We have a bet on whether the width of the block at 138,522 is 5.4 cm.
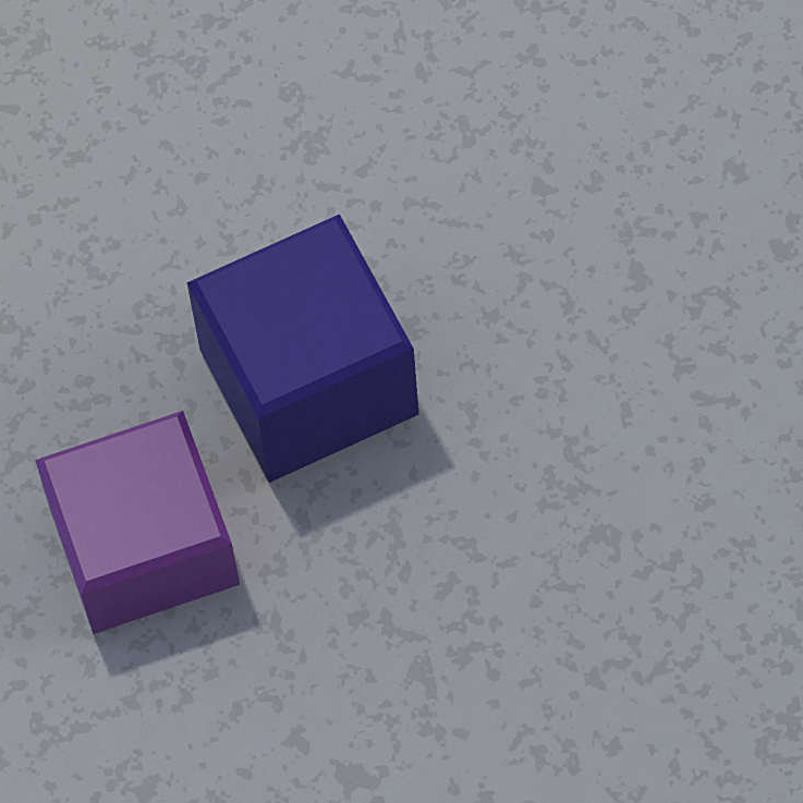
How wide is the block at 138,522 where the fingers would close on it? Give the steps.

Distance from the camera ≈ 52.6 cm
Edges: (63, 547), (214, 496)
Apparent span = sqrt((214 - 63)^2 + (547 - 496)^2) = 159 px
Focal length ≈ 3890 px
Physical span = distance from the camera * apparent span / focal length = 52.6 * 159 / 3890 = 2.1 cm
